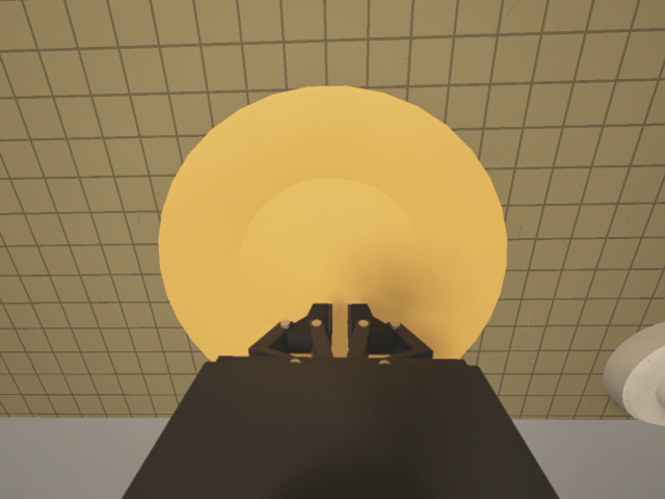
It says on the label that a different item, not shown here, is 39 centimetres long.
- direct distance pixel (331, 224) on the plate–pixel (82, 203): 17.3 centimetres
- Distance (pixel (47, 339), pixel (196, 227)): 18.2 centimetres
